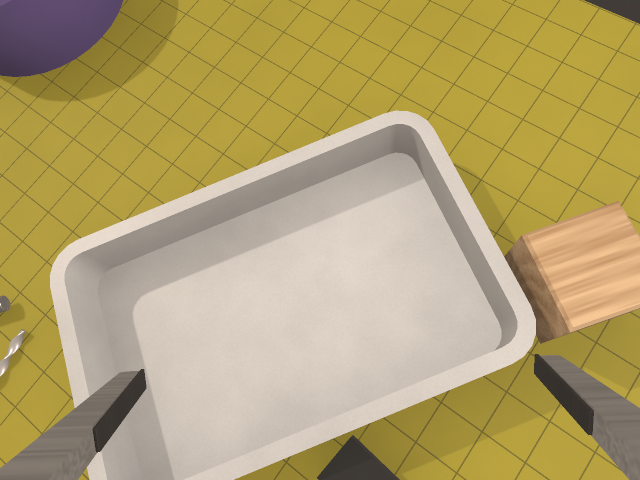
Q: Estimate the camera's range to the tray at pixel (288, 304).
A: ~0.23m
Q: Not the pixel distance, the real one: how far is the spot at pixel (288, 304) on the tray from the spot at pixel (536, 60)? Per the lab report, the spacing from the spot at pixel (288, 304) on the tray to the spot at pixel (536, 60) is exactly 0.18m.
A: 0.18m
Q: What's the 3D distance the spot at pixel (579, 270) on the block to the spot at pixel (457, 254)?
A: ~0.056m
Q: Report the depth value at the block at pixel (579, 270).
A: ~0.187m
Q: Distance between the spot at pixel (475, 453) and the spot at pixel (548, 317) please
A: ~0.064m
